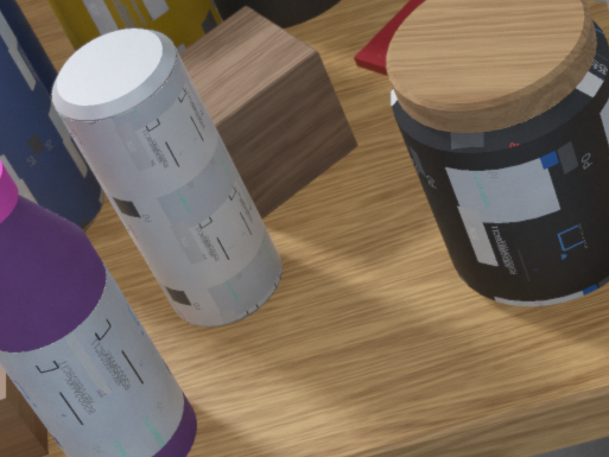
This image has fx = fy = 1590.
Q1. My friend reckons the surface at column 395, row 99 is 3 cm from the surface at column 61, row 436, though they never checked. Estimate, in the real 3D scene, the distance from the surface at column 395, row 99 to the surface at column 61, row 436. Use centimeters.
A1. 18.8cm

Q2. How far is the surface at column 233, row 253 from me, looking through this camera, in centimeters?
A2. 67.4cm

